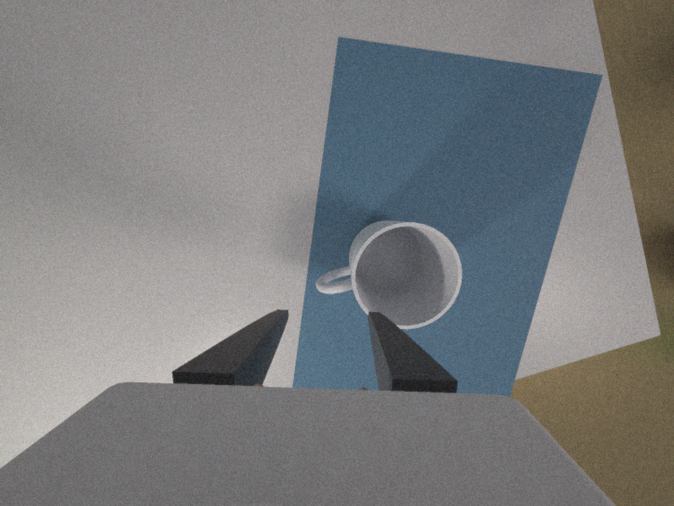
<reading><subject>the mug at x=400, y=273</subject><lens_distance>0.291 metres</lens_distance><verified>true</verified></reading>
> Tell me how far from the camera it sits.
0.291 metres
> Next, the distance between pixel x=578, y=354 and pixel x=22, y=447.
0.786 metres
